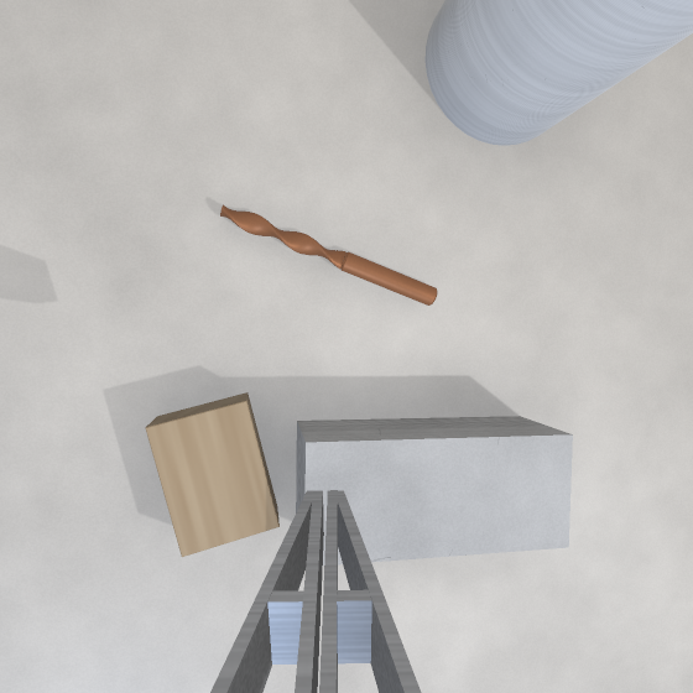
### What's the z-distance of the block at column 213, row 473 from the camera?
About 17.7 centimeters.

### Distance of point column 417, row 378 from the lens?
About 21.3 centimeters.

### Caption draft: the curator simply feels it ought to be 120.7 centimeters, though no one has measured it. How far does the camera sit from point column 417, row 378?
About 21.3 centimeters.

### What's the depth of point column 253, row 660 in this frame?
About 7.1 centimeters.

